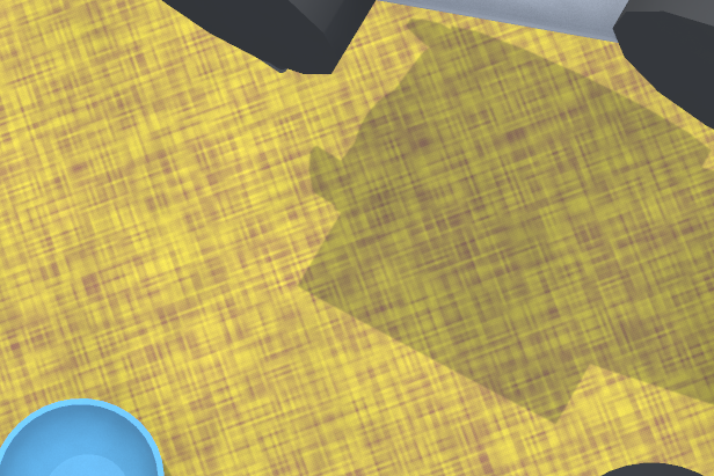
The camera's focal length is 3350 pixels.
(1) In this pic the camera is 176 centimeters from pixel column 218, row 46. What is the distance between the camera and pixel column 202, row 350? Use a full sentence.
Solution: Measured from the camera, pixel column 202, row 350 is 171 centimeters away.
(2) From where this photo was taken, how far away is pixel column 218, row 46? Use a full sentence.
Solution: Pixel column 218, row 46 has a depth from the camera of 176 centimeters.
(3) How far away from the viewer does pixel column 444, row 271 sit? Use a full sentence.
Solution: Seen from the camera, pixel column 444, row 271 lies at a depth of 171 centimeters.
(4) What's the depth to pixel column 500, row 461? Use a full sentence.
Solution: The z-distance from the camera to pixel column 500, row 461 is 168 centimeters.
